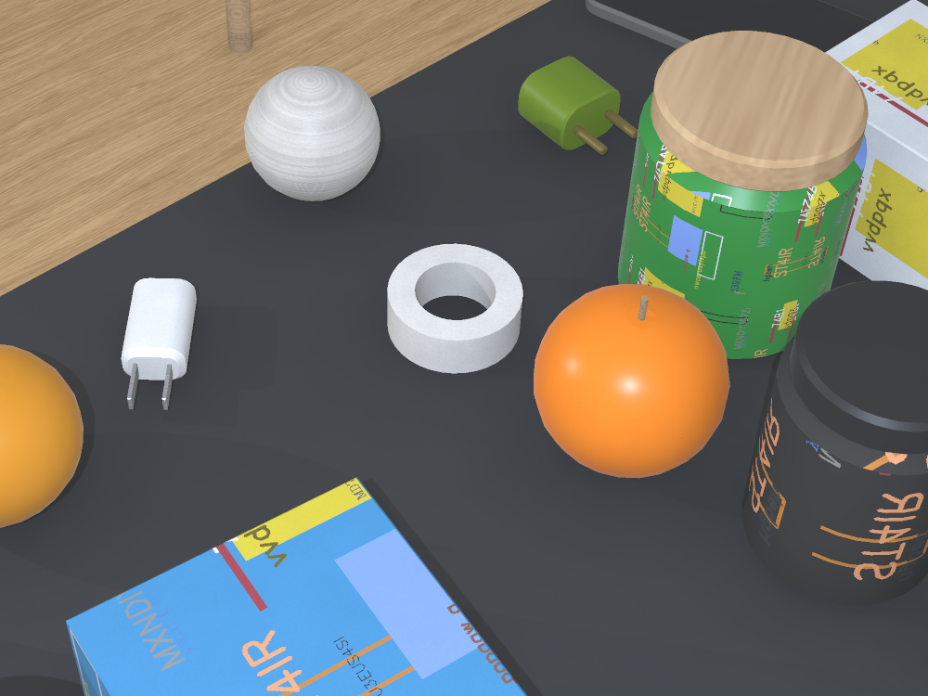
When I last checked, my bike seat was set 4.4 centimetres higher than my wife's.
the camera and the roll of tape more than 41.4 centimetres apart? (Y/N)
Y
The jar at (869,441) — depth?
51.6 centimetres or so.
